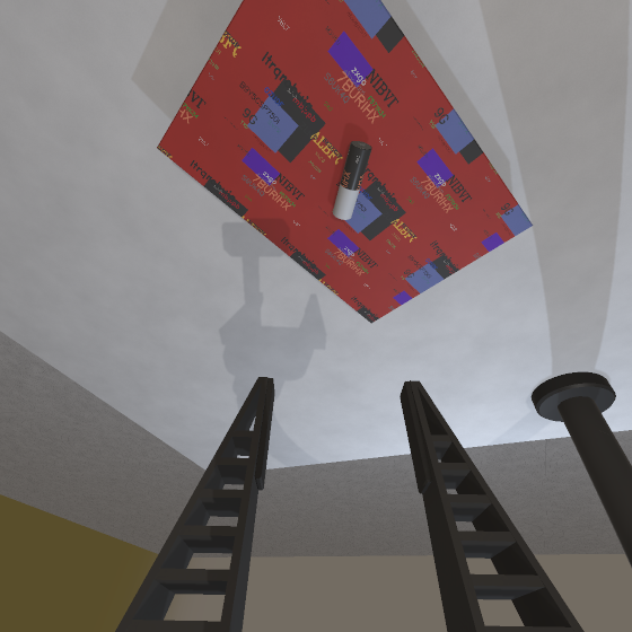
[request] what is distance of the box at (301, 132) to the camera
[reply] 8.8 in
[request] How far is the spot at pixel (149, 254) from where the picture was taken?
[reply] 14.1 in
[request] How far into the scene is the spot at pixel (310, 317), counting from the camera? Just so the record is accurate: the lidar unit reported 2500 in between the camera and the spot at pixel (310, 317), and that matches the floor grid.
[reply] That 2500 in doesn't fit this picture. I'd estimate 15.9 in.
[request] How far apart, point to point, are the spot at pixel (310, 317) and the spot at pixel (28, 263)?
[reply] 12.6 in
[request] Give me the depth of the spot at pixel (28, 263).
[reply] 15 in
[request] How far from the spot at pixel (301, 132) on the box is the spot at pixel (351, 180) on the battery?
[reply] 1.7 in
